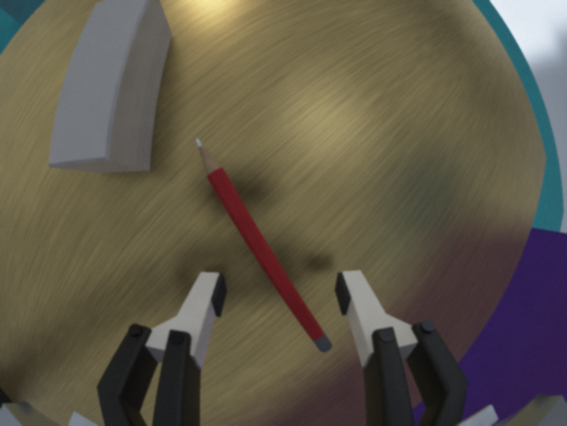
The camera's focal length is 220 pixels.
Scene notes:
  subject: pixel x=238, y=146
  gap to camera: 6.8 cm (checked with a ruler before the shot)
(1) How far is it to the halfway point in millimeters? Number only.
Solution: 34
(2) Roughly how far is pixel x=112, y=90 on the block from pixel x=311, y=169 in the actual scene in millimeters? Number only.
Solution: 63
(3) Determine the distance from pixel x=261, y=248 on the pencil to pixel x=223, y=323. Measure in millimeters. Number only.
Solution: 33
